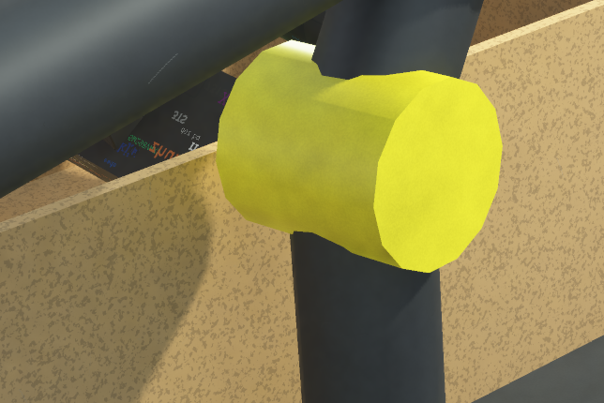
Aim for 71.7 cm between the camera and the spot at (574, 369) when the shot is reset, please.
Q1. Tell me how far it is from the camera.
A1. 107.6 cm.

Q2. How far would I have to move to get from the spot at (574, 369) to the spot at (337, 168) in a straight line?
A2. 30.5 cm.

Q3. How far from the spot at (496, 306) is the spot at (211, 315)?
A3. 17.8 cm.

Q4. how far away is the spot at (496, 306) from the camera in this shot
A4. 104.7 cm.

